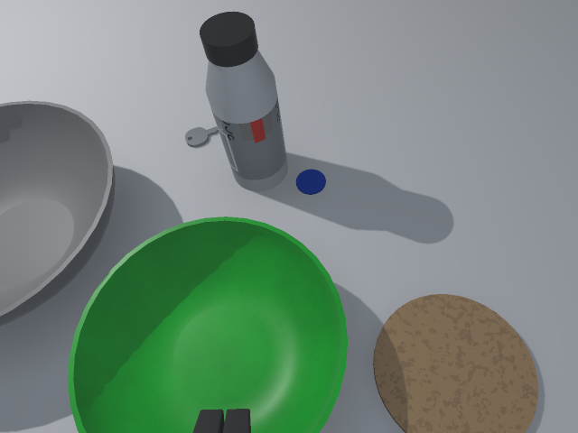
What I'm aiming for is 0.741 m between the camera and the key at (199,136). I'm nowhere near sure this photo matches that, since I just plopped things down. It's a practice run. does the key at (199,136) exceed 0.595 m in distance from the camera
Nope.
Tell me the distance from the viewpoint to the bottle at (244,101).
Approximately 0.245 m.
